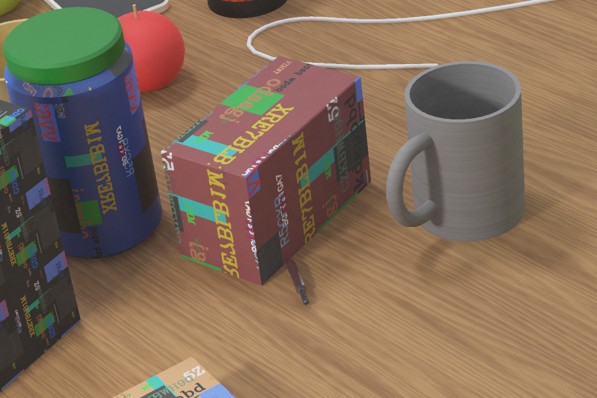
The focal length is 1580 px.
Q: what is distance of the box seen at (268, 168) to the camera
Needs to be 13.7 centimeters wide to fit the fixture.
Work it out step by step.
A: Actual span ≈ 10.2 cm
Opposite edges: (215, 108), (325, 224)
Span in the image = √((325 - 215)² + (224 - 108)²) = 160 px
Depth = focal length × actual span / span in the image = 1580 × 10.2 / 160 = 100.7 cm
